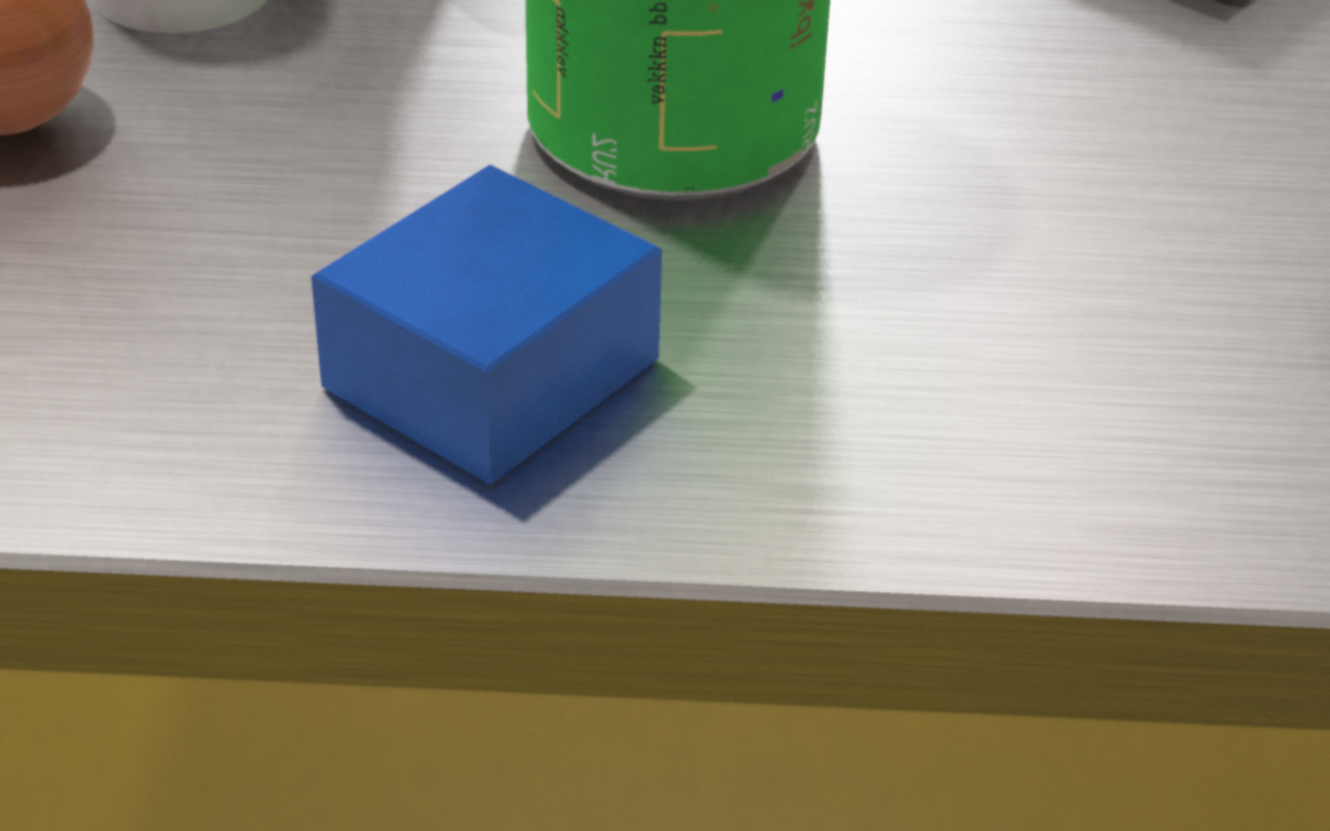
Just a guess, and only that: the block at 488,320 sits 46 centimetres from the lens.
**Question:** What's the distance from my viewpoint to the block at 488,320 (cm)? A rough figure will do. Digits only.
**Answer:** 41

